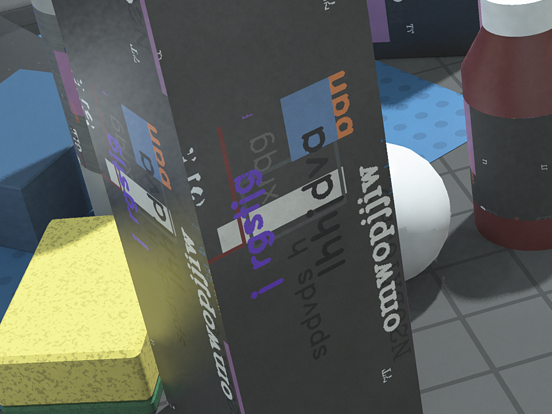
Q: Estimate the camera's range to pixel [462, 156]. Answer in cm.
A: Roughly 56.2 centimeters.
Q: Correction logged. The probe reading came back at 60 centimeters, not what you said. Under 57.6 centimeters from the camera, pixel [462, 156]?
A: No.
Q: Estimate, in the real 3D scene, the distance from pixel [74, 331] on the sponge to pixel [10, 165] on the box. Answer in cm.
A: Roughly 13.8 centimeters.
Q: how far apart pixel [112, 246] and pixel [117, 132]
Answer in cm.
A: Roughly 14.4 centimeters.
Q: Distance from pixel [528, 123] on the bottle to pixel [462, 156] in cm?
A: Roughly 10.9 centimeters.
